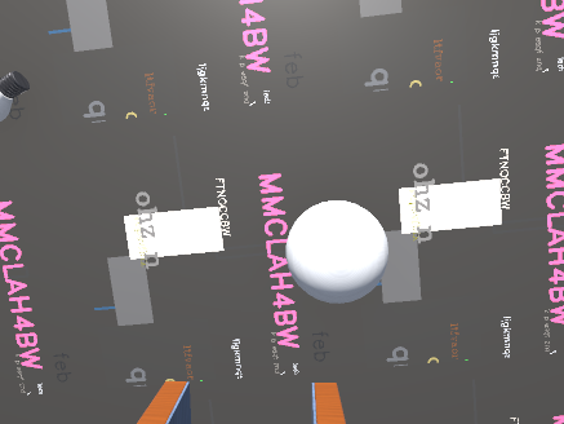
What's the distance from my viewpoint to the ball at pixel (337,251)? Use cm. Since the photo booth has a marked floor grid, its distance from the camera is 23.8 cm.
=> 23.8 cm
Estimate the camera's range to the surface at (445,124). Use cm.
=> 29.5 cm
